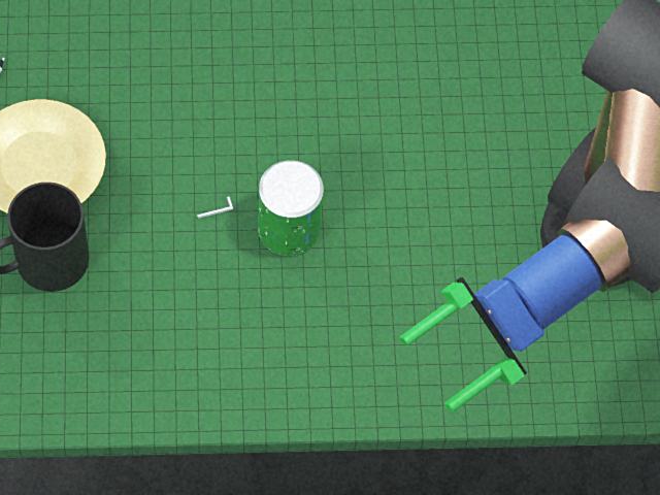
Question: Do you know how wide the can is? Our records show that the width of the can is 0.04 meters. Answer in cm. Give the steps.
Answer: True size = 4.0 cm, as given
No estimate is needed, so the answer is 4.0 cm.
